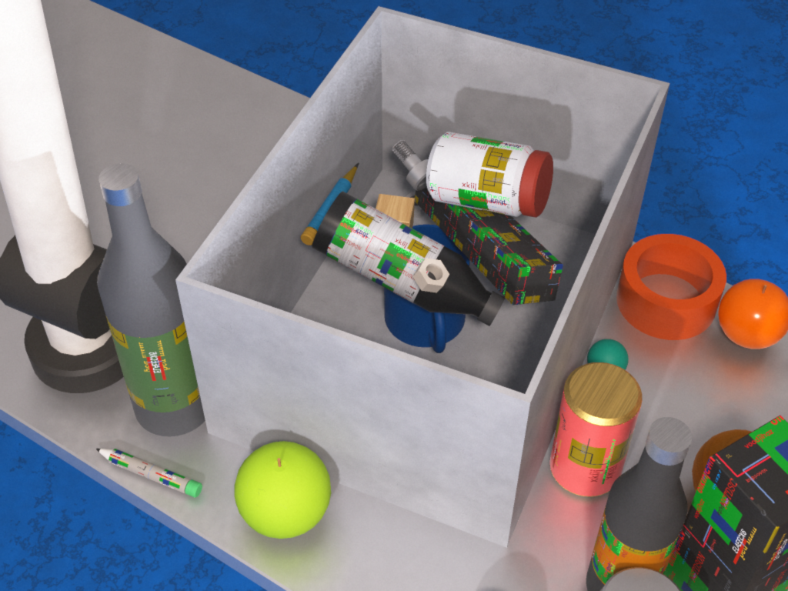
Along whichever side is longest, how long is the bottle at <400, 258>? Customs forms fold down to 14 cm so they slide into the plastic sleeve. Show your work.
Distance from the camera ≈ 104.2 cm
Edge pixels: (324, 217), (497, 312)
Apparent size = sqrt((497 - 324)^2 + (312 - 217)^2) = 197 px
Focal length ≈ 1160 px
Real size = distance from the camera * apparent size / focal length = 104.2 * 197 / 1160 = 17.7 cm
